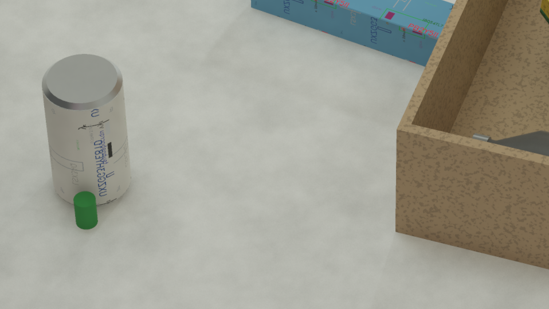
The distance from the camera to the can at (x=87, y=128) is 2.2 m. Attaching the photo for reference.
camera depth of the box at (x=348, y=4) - 2.4 m.
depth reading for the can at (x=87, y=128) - 2.2 m.
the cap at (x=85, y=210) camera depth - 2.2 m.
